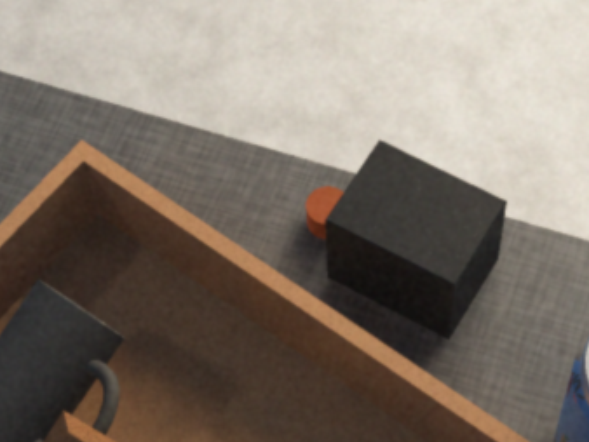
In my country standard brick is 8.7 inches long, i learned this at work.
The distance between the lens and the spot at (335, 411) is 43 inches.
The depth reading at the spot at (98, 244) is 45 inches.
